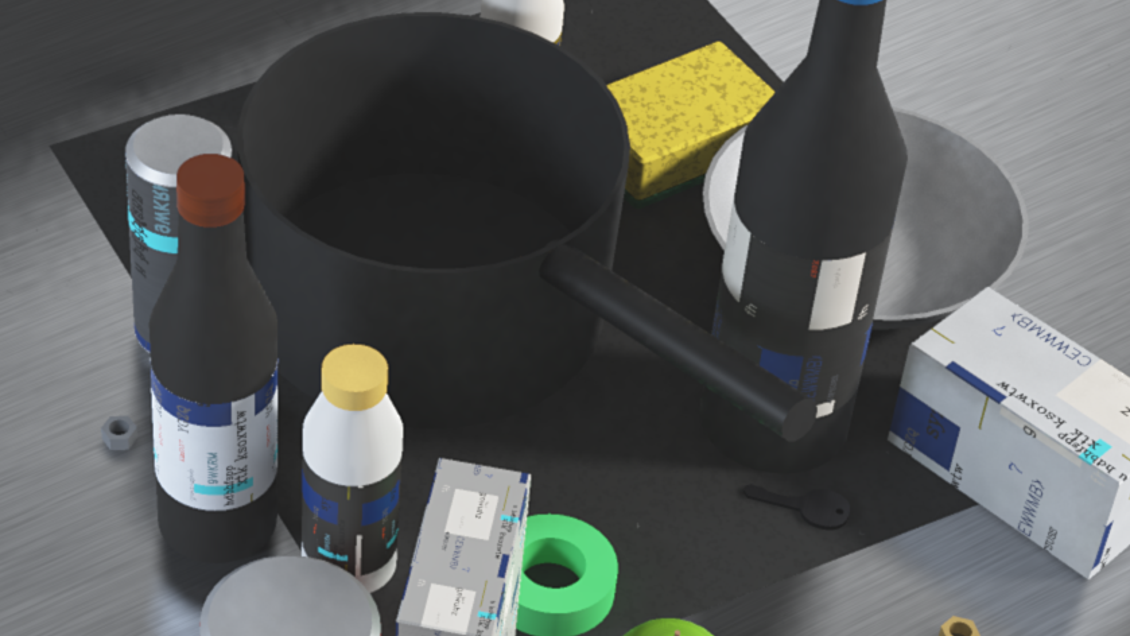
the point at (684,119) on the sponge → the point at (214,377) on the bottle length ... 1.3 feet
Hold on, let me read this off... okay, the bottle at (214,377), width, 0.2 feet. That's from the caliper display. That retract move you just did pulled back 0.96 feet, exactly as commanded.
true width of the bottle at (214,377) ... 0.2 feet
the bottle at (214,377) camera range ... 4.4 feet
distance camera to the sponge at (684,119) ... 5.3 feet
